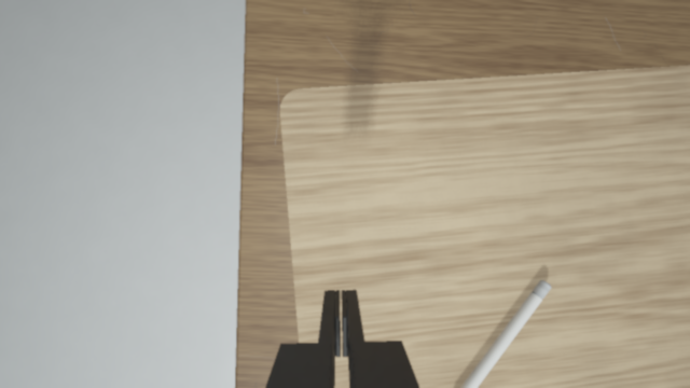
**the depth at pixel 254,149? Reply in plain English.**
Along the camera's viewing axis, pixel 254,149 is 20.1 cm out.

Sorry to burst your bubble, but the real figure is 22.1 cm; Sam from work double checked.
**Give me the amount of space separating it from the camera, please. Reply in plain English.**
The scene depth at pixel 254,149 is 22.1 cm.

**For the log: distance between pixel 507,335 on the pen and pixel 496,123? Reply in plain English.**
The distance from pixel 507,335 on the pen to pixel 496,123 is 14.9 cm.

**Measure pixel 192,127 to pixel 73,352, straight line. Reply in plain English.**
Straight-line distance, pixel 192,127 to pixel 73,352: 82.9 cm.

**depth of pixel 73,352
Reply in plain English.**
Pixel 73,352 has a depth from the camera of 105.3 cm.

